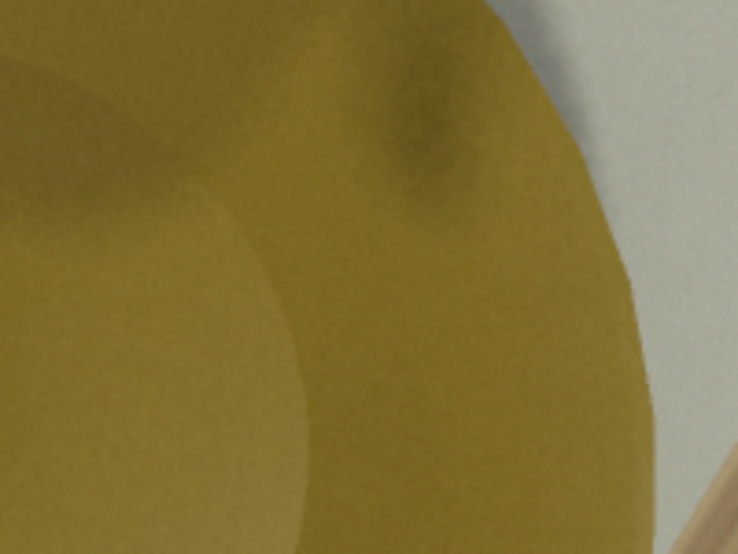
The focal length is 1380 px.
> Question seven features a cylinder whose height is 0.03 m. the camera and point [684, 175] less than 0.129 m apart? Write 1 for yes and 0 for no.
0
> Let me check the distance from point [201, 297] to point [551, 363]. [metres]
0.048 m.
